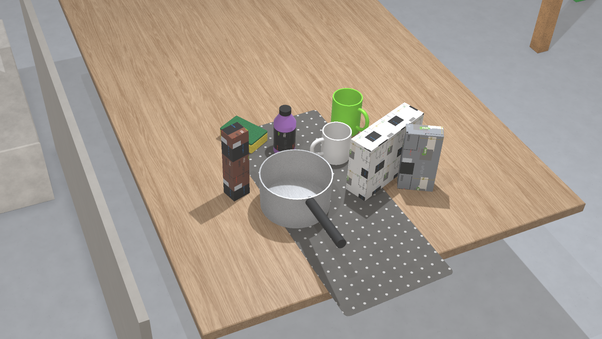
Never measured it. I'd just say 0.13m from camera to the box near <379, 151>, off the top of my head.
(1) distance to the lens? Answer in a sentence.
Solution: The camera sees the box near <379, 151> at a depth of 1.73m.
